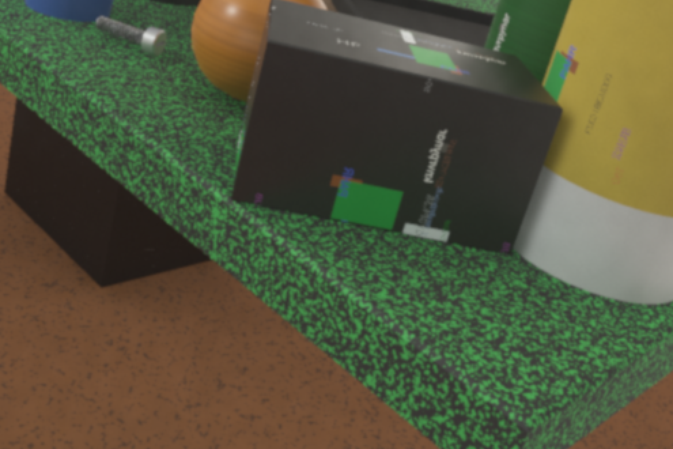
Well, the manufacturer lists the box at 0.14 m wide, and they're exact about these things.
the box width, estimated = 0.14 m
